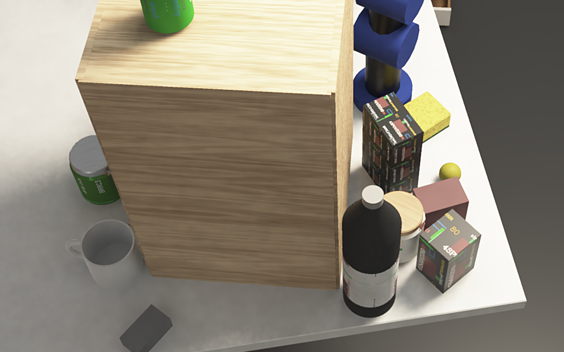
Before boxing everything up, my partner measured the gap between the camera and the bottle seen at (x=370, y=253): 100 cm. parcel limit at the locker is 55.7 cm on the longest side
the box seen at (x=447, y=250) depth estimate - 108.3 cm
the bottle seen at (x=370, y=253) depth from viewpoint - 100 cm
